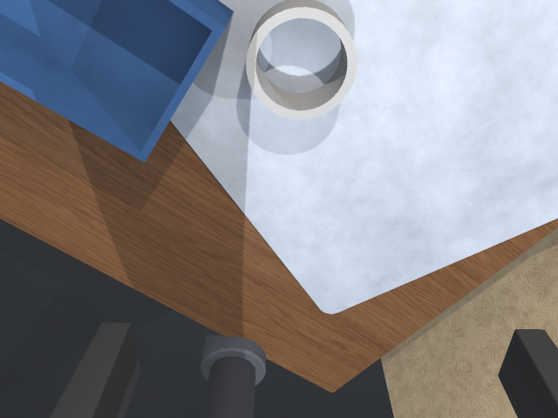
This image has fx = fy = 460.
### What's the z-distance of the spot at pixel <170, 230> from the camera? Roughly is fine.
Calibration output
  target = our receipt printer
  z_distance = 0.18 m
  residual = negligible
0.53 m.

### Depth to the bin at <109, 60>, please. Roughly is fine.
0.42 m.

